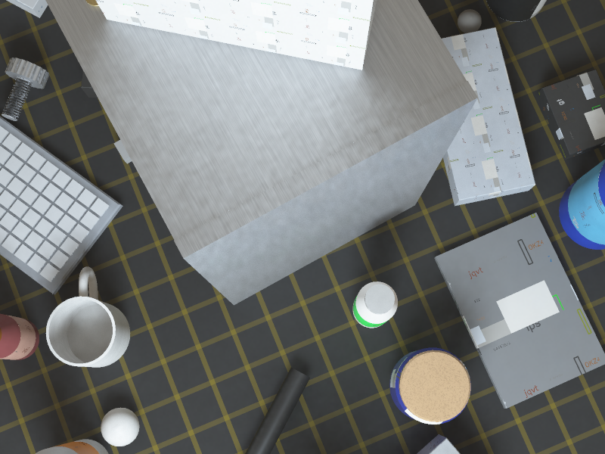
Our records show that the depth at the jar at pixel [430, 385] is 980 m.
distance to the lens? Roughly 982 mm. The 980 m figure must have the wrong number or unit.
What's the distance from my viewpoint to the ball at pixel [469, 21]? about 1122 mm
